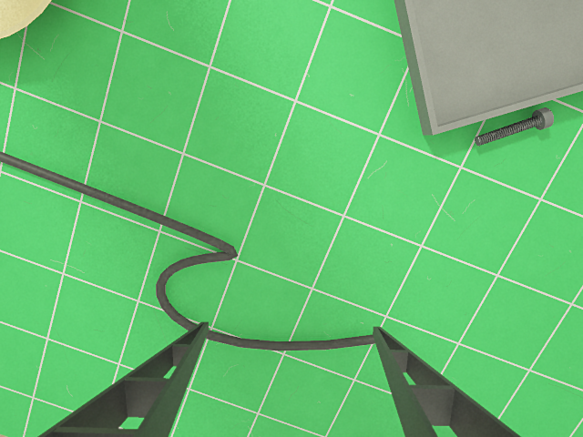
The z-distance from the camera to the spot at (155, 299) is 24.1 cm.
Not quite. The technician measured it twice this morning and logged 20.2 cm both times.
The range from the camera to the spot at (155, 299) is 20.2 cm.
